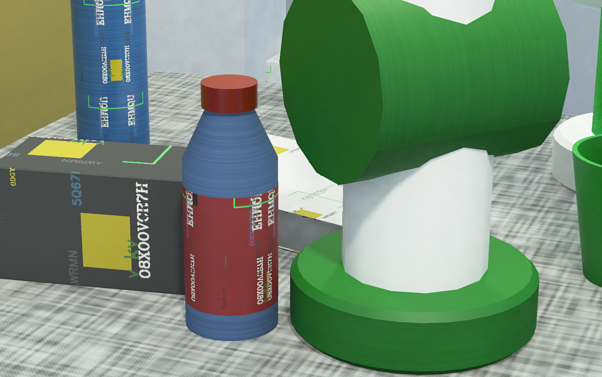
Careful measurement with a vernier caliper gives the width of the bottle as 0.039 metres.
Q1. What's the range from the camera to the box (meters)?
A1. about 0.615 metres

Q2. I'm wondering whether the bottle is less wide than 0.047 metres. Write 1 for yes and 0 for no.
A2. 1

